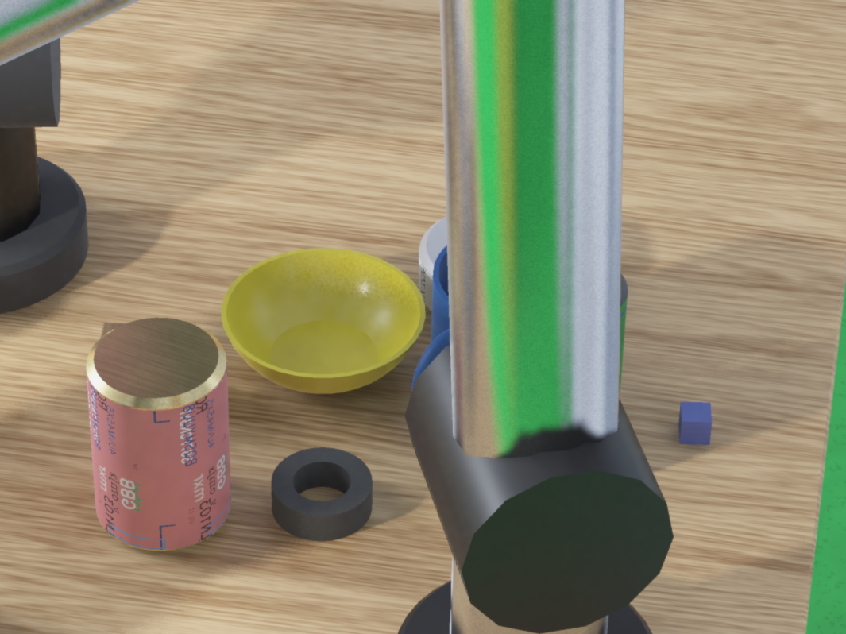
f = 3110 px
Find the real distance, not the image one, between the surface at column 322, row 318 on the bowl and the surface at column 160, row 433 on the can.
23 cm
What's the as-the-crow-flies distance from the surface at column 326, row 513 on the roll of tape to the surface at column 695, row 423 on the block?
22 cm
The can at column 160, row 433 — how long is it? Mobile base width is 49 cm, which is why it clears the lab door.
13 cm
